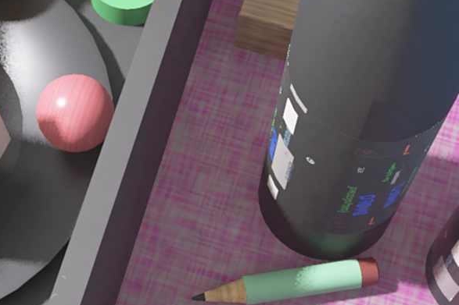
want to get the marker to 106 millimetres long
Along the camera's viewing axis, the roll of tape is 648 millimetres out.
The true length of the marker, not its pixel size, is 101 millimetres.
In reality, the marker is 15 millimetres wide.
